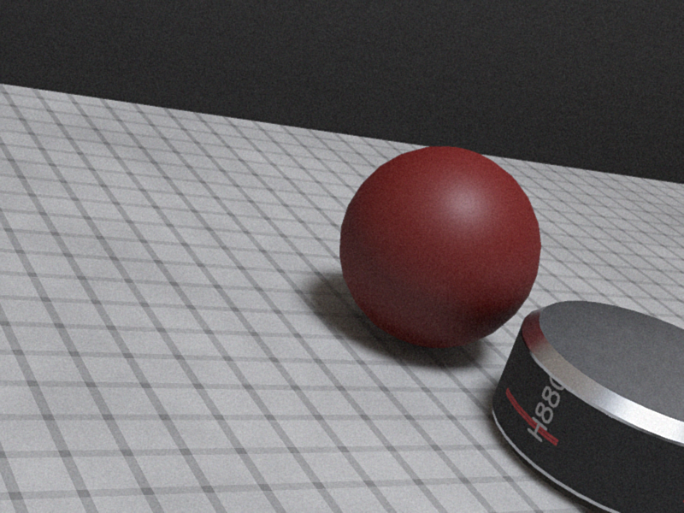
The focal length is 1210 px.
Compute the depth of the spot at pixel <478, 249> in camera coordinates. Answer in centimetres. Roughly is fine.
Approx. 37 cm.
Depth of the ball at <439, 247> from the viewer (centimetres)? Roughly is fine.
Approx. 37 cm.
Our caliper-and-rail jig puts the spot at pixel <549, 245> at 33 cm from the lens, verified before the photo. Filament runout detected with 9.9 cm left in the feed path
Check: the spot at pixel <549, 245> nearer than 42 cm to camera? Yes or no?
Yes.
